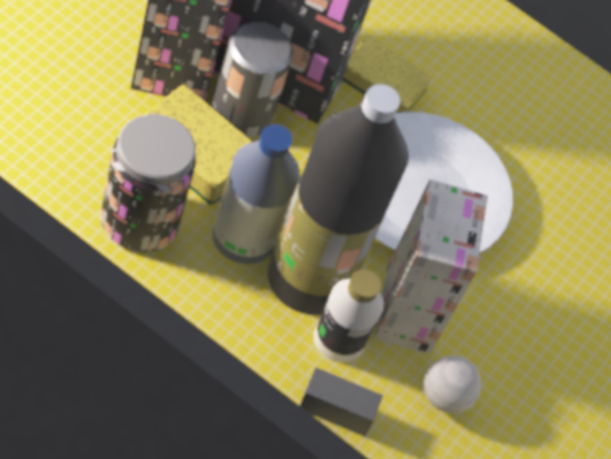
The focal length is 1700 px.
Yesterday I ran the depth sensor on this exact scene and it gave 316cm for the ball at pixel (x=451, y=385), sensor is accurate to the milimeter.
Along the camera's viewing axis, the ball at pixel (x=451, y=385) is 316cm out.
